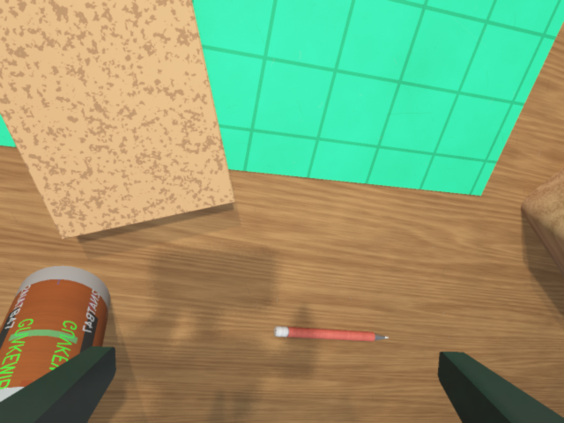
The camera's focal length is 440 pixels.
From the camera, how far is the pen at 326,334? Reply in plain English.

Approximately 15.4 inches.

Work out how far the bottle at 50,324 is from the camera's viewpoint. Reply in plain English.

Estimated at 10.3 inches.

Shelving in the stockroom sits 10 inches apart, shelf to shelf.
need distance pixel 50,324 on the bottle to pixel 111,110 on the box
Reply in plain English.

~5.3 inches

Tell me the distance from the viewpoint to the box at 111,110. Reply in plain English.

That's 9 inches.

